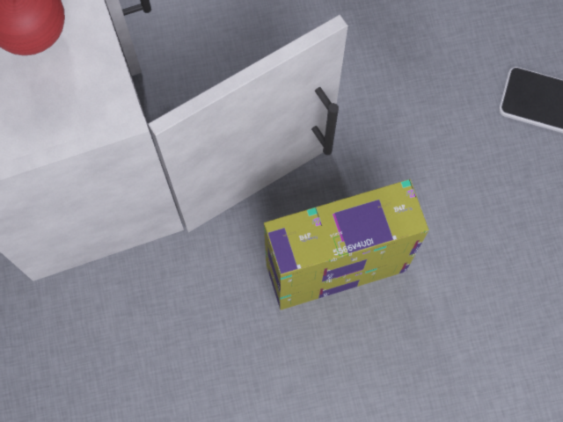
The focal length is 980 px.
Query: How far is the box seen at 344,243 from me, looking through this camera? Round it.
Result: 102 cm
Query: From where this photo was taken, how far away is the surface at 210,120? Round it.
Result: 95 cm
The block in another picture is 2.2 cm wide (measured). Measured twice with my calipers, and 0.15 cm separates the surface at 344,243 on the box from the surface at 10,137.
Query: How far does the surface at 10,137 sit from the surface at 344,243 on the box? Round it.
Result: I think there's been a mix-up: it looks like 35 cm, not 0.15 cm.
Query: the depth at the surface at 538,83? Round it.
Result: 128 cm
